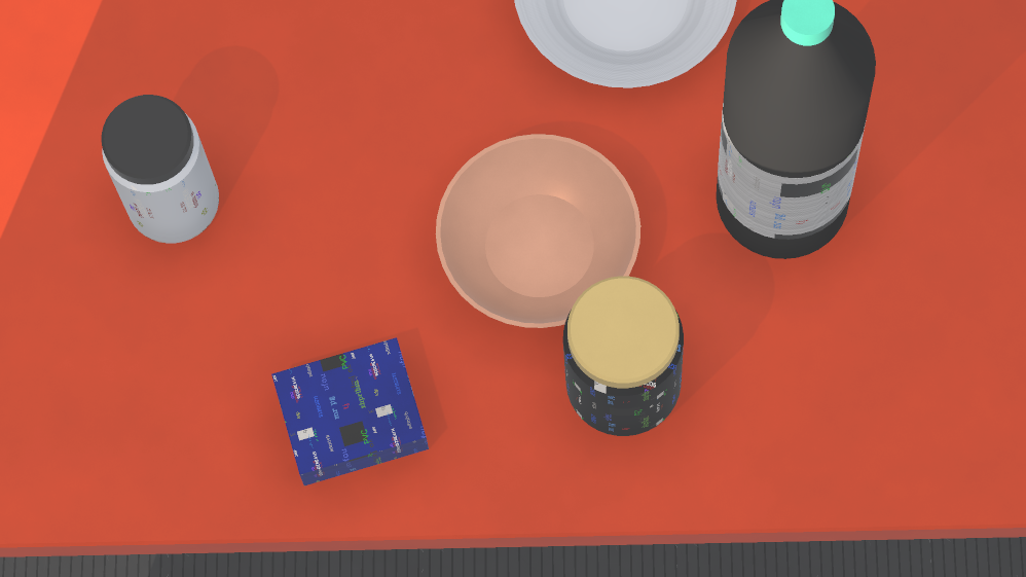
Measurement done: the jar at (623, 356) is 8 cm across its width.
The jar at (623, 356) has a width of 8 cm.
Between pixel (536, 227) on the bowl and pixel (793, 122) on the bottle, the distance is 32 cm.
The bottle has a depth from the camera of 201 cm.
